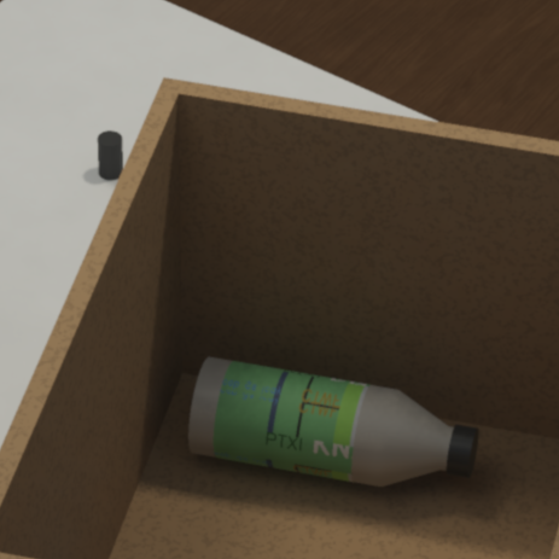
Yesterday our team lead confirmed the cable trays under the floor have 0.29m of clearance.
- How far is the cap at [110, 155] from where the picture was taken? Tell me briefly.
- It's 2.37m away.
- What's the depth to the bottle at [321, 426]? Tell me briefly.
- The depth is 2.14m.
